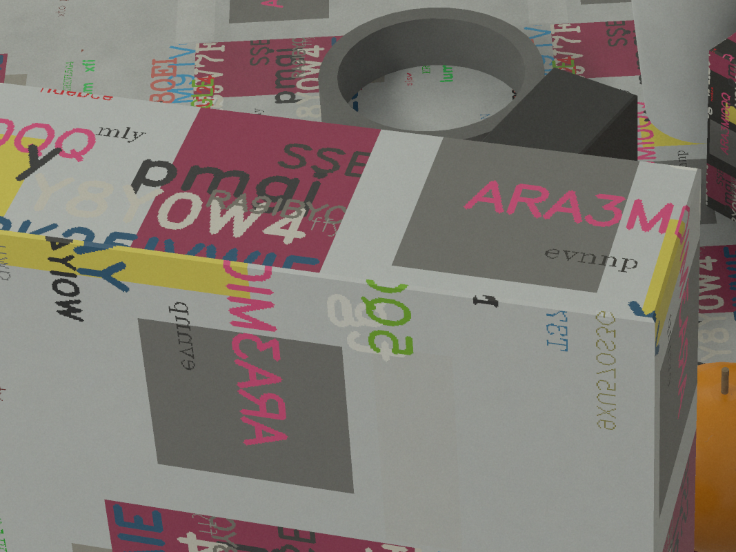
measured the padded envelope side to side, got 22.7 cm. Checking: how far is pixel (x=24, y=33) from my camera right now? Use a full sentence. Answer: In camera coordinates, pixel (x=24, y=33) has a depth of 131 cm.
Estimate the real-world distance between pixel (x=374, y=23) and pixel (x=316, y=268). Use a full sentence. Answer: Between pixel (x=374, y=23) and pixel (x=316, y=268), the distance is 54.8 cm.
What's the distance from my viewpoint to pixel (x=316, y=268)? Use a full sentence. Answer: The z-distance from the camera to pixel (x=316, y=268) is 72.2 cm.
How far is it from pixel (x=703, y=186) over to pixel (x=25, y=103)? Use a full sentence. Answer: The Euclidean distance from pixel (x=703, y=186) to pixel (x=25, y=103) measures 48 cm.
